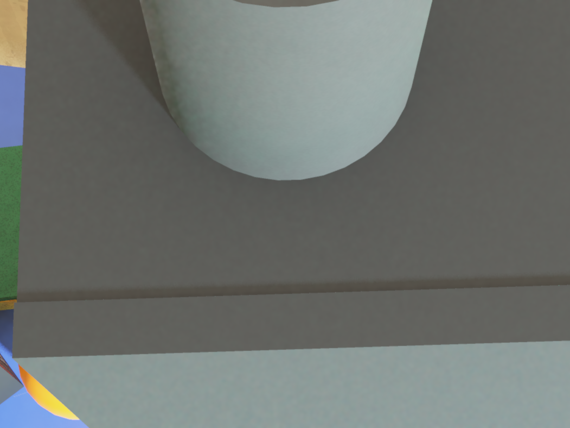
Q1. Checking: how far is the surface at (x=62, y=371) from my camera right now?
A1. Maybe 0.287 meters.

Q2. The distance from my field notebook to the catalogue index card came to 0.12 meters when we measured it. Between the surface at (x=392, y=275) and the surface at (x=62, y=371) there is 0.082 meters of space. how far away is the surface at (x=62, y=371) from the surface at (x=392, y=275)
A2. You said it's 0.082 meters.

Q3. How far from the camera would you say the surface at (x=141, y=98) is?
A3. It's 0.293 meters away.

